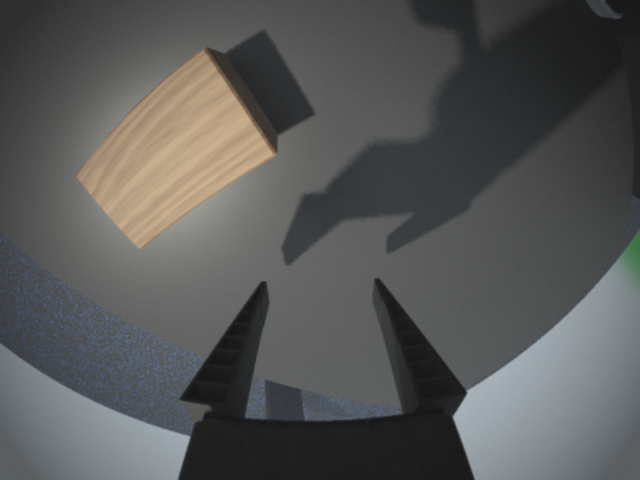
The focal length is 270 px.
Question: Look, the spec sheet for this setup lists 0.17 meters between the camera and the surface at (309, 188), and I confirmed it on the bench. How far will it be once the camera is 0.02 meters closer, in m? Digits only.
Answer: 0.15

